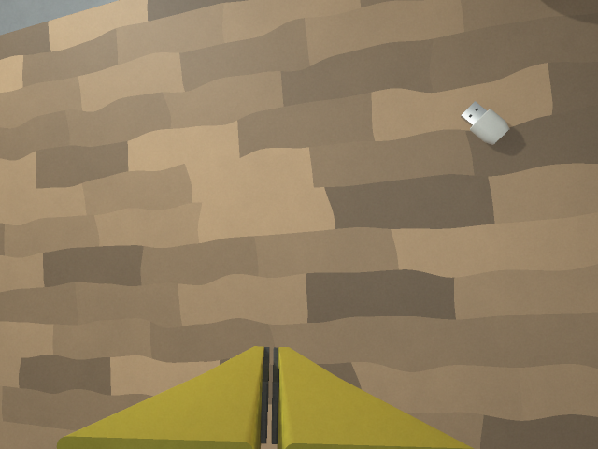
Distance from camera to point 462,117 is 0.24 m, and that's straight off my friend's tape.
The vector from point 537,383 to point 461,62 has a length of 0.176 m.
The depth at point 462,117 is 0.24 m.
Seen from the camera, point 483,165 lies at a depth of 0.241 m.
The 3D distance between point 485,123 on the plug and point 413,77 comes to 0.049 m.
